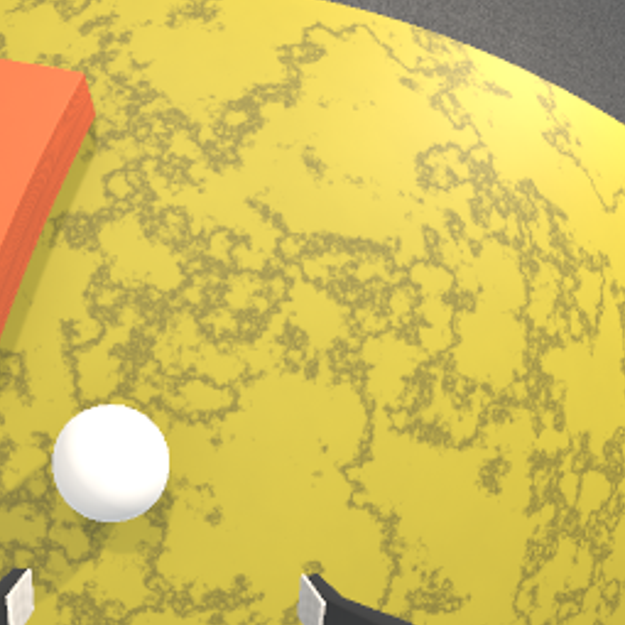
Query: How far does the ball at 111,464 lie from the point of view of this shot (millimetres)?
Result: 187 mm
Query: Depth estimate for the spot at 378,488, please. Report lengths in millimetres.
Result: 275 mm
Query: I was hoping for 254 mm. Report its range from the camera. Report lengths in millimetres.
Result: 275 mm
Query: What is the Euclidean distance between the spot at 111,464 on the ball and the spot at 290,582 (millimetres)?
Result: 133 mm
